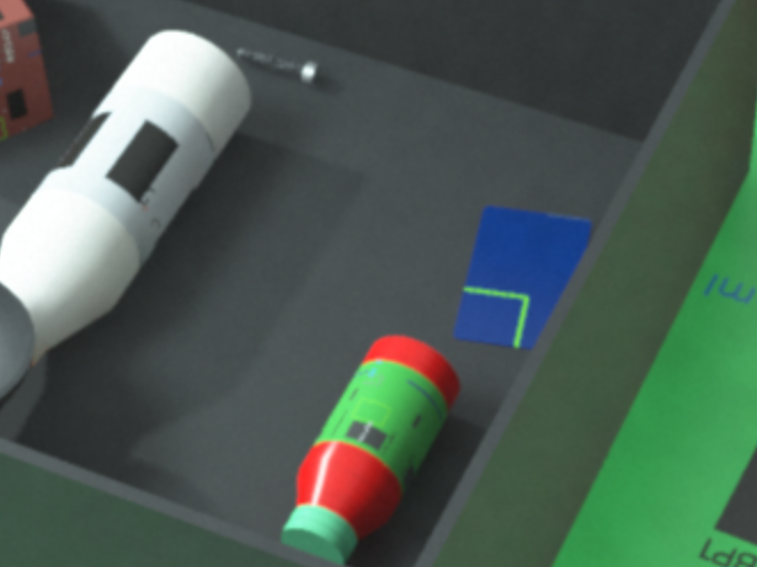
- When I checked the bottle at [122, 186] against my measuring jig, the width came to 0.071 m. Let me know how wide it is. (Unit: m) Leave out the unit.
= 0.071
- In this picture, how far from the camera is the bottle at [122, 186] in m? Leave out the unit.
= 1.333
